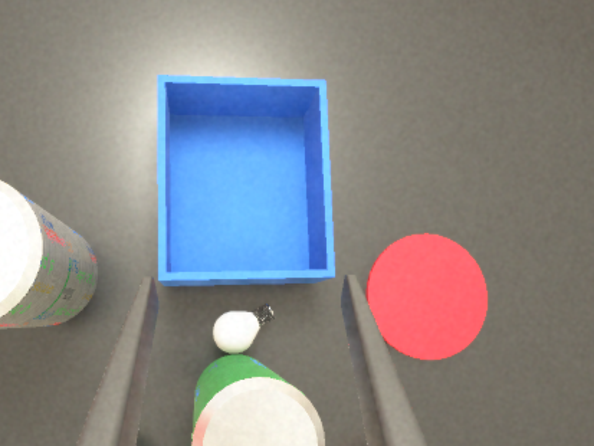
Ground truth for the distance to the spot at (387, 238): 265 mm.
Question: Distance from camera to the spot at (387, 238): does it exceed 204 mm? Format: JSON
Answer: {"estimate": true}

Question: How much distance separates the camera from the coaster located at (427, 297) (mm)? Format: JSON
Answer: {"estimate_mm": 260}

